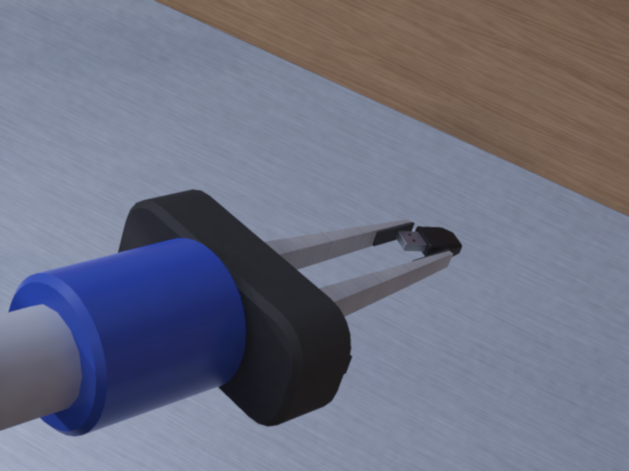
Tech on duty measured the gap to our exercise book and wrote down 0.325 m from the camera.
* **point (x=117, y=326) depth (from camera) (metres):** 0.515
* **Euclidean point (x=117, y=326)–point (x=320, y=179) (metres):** 0.489
